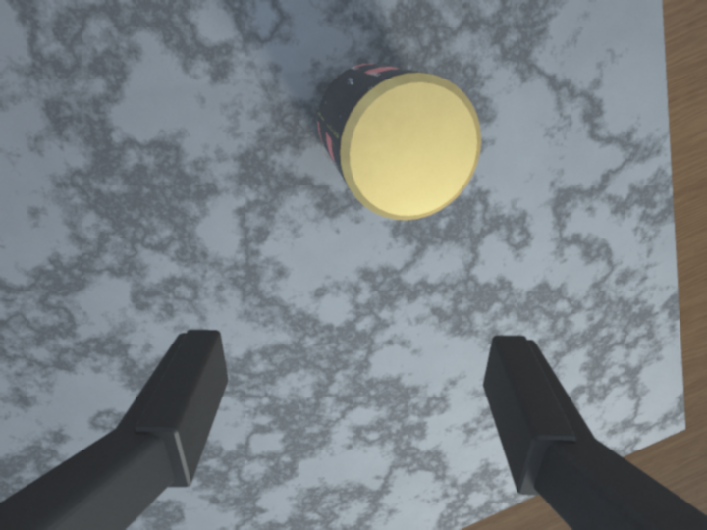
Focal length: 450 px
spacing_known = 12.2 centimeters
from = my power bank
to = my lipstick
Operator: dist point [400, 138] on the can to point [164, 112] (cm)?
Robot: about 17 centimeters
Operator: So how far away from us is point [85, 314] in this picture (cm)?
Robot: about 34.9 centimeters
